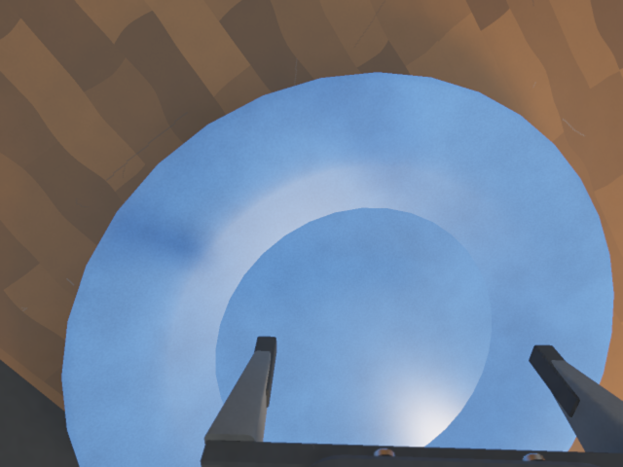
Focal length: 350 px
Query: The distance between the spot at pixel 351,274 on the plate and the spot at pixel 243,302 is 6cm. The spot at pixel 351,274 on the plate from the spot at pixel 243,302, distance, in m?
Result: I get 0.06 metres.
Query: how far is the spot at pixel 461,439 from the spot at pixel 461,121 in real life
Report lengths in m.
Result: I get 0.198 metres.
